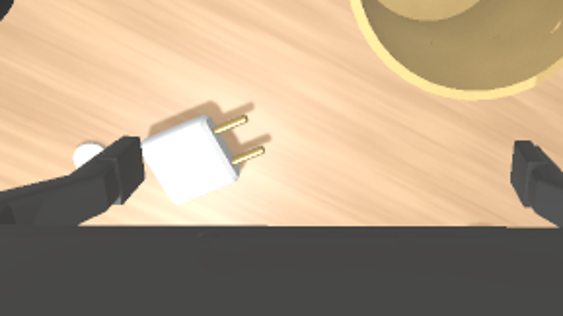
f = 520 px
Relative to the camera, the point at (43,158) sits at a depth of 30.6 cm.
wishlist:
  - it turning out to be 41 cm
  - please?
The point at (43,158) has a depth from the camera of 30.6 cm.
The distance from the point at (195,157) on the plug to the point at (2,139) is 10 cm.
